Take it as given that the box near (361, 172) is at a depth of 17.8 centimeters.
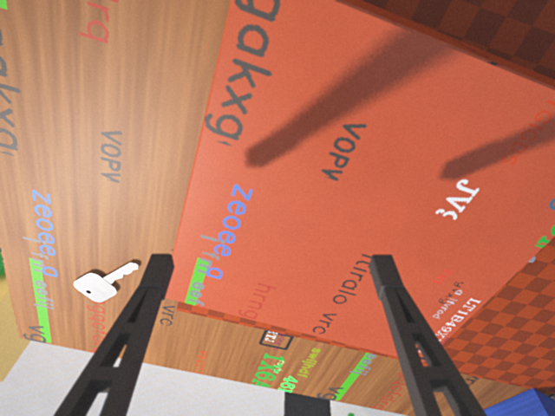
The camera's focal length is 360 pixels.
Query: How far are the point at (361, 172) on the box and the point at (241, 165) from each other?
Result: 5.9 centimeters.
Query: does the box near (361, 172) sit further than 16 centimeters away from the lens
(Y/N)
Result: Y.
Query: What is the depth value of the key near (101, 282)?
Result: 33.6 centimeters.
